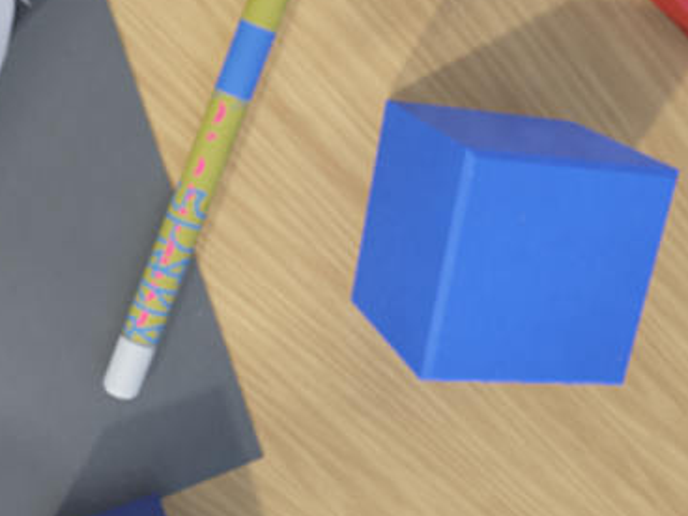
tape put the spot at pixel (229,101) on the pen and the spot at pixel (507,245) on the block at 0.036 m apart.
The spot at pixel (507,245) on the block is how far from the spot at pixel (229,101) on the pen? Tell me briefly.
I get 0.036 m.
